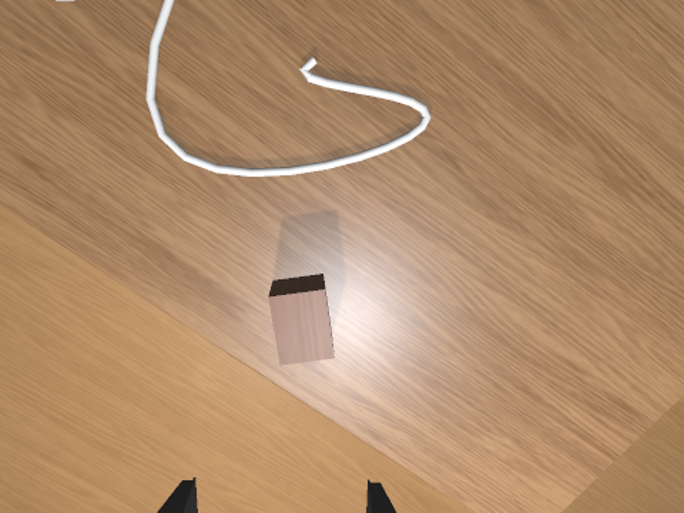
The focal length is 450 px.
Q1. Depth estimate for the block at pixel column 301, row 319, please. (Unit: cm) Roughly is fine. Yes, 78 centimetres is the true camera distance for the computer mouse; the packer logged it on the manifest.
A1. roughly 25 centimetres

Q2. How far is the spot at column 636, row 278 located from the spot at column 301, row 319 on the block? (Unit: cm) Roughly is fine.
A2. roughly 21 centimetres

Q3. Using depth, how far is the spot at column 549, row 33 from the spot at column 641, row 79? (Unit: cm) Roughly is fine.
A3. roughly 6 centimetres

